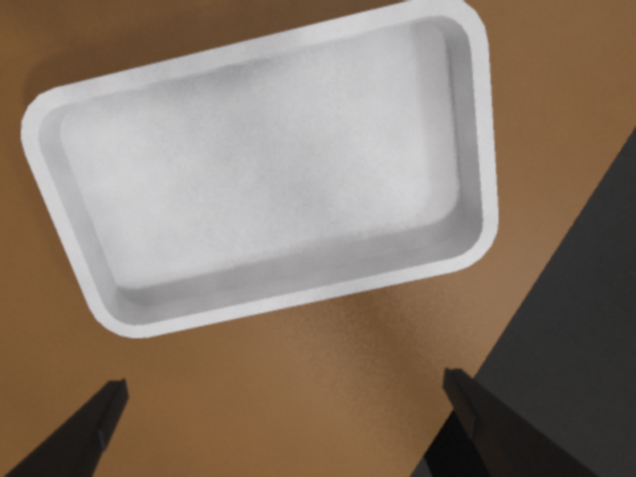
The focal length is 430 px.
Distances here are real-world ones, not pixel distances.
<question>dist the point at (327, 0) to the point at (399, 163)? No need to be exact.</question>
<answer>3 inches</answer>
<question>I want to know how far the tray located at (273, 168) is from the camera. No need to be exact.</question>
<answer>9 inches</answer>
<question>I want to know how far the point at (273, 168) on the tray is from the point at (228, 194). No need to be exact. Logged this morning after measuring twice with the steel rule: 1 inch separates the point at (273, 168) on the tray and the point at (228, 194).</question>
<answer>1 inch</answer>
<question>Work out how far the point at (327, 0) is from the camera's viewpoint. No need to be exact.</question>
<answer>7 inches</answer>
